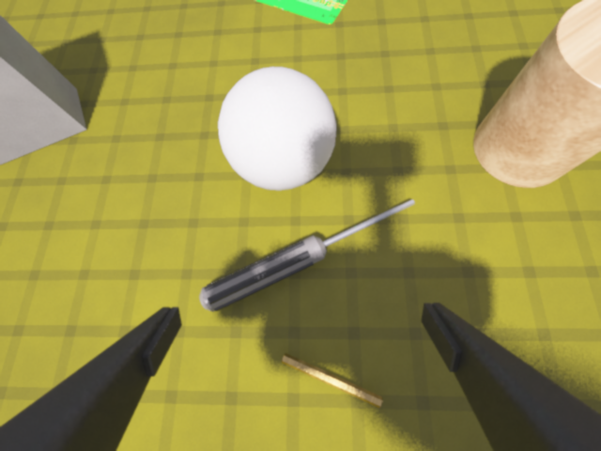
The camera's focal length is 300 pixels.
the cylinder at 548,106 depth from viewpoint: 139 mm
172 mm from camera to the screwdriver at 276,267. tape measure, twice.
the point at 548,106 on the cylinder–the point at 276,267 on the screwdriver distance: 156 mm
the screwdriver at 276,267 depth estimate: 172 mm
